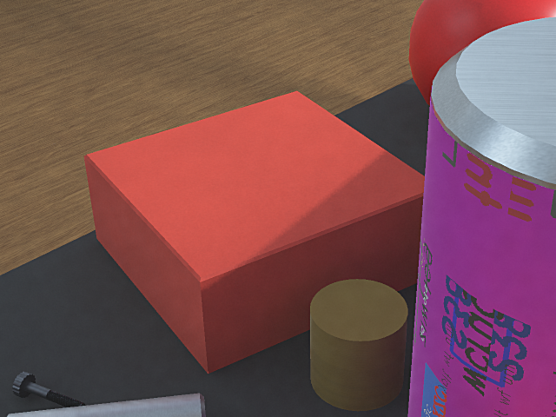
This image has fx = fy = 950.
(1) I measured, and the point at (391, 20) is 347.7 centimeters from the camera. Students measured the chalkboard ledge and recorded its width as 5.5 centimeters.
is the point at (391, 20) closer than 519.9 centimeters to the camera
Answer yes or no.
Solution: Yes
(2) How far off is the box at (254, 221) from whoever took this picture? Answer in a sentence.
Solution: It's 38.6 centimeters away.
